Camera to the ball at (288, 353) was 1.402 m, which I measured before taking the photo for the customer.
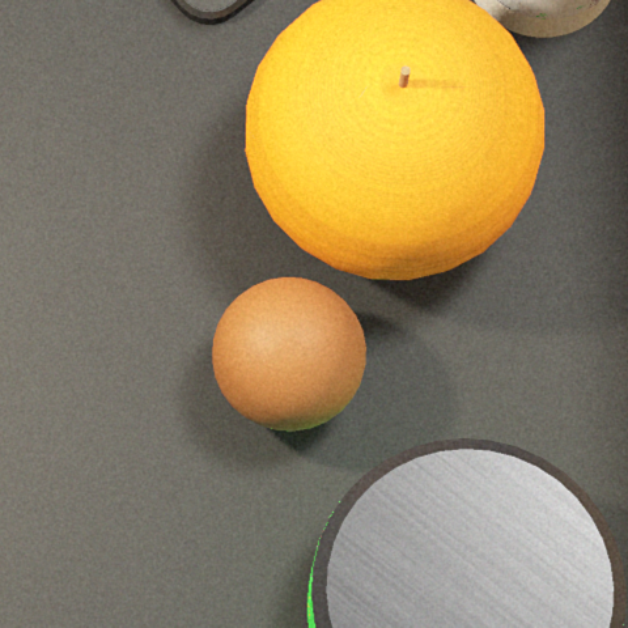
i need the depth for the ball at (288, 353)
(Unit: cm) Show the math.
Distance = 140.2 cm (from the question)
Answer: 140.2 cm
